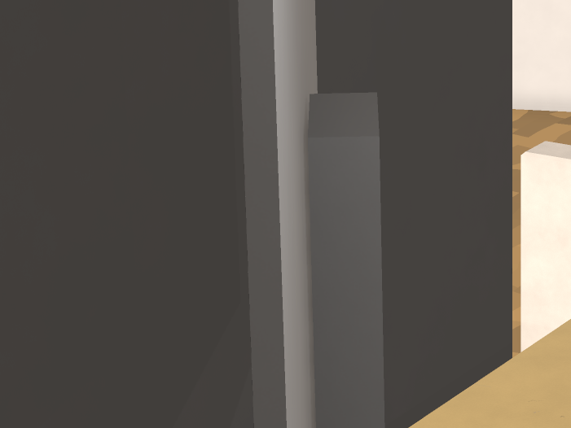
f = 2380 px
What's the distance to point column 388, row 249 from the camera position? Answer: 147.1 cm from the camera.
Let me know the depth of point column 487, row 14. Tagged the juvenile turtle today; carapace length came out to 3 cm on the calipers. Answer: Roughly 152.6 cm.
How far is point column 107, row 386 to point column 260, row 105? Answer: Estimated: 71.3 cm.
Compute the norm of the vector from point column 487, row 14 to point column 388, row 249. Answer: Estimated: 17.3 cm.
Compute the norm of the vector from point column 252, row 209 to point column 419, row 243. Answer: They're about 94.2 cm apart.
